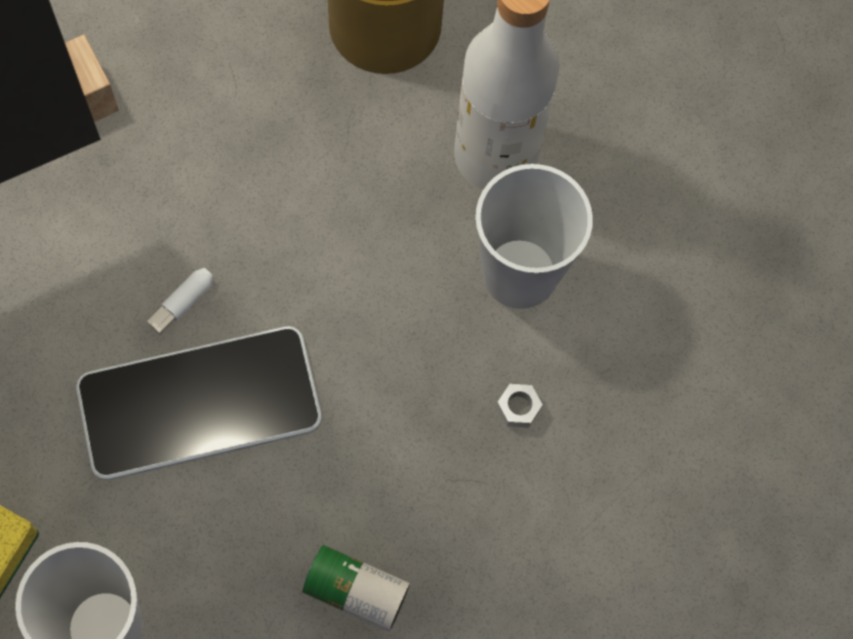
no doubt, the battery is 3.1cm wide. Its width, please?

I'll go with the given 3.1cm.

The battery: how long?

6.1cm end to end.

